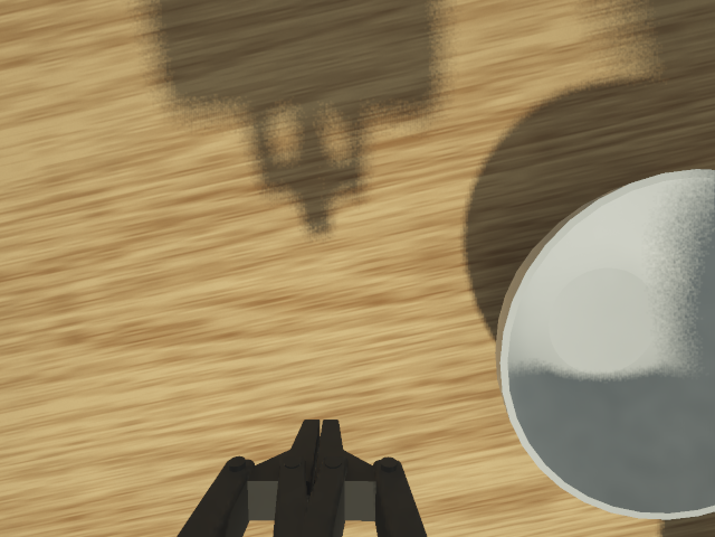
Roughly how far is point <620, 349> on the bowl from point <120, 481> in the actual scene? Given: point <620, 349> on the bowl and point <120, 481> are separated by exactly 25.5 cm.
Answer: 25.5 cm
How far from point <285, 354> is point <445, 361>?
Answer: 7.8 cm
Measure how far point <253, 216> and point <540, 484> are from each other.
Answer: 19.6 cm
